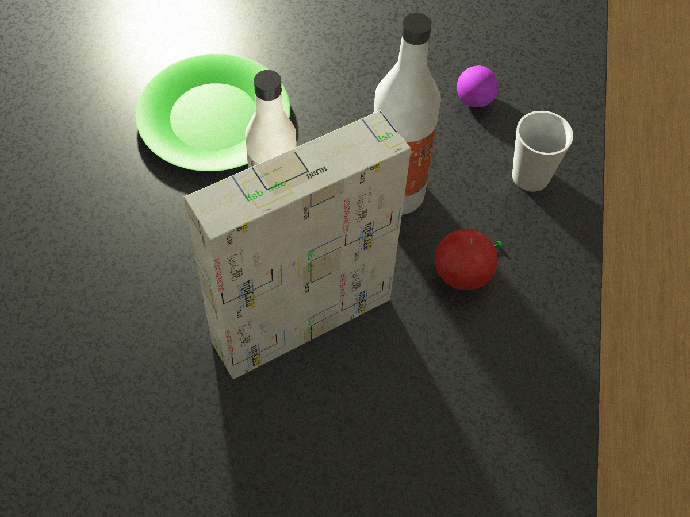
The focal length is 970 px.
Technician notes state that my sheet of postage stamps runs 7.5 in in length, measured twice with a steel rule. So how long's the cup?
4.1 in

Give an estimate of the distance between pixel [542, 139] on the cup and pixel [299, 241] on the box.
17.8 in

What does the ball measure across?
2.2 in

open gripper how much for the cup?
2.5 in

